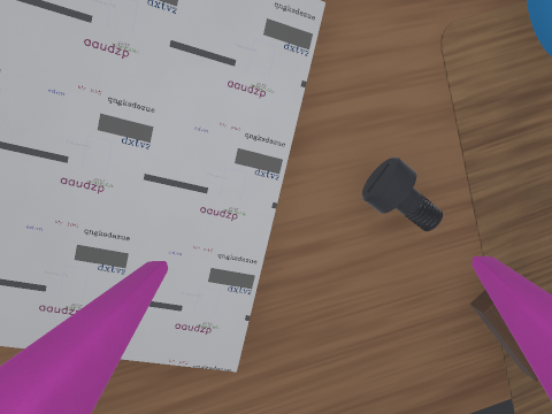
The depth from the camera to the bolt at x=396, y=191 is 18cm.
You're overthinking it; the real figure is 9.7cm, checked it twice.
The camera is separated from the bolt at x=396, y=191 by 9.7cm.
